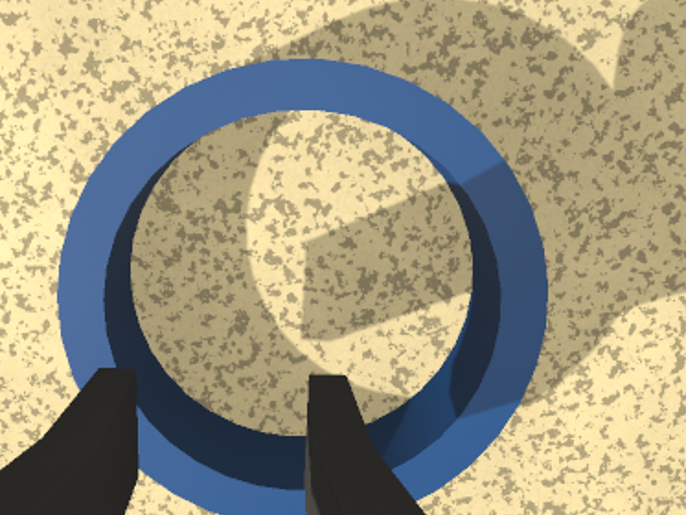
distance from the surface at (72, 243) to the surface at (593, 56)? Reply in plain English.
Straight line: 11.1 centimeters.
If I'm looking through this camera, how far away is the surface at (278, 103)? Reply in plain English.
Roughly 13.5 centimeters from the viewpoint.
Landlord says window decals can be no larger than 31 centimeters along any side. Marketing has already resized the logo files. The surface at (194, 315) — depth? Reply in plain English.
It's about 16.8 centimeters away.
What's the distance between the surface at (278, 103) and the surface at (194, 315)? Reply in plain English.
Estimated: 5.7 centimeters.
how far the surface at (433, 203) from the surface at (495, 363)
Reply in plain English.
approx 3.8 centimeters
